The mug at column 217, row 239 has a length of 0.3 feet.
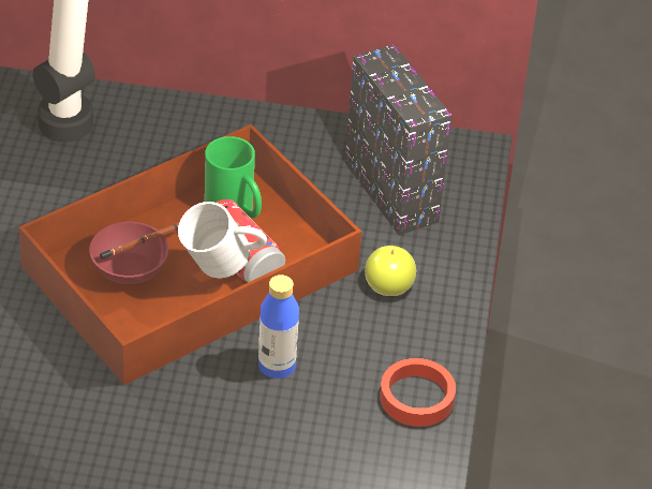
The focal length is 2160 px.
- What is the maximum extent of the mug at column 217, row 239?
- 0.3 feet.
